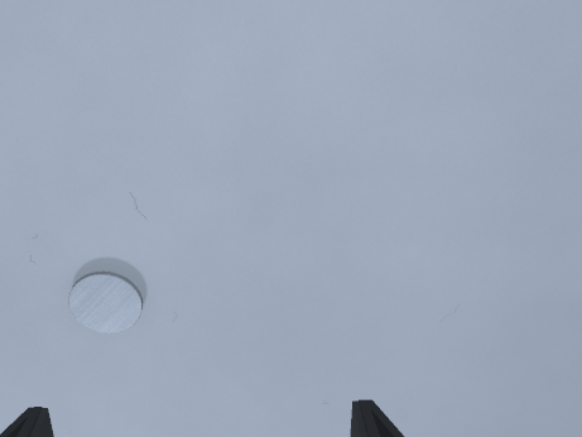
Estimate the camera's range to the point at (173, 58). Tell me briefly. 5.7 in or so.
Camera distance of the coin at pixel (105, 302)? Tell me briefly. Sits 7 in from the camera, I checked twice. That's 7 in.
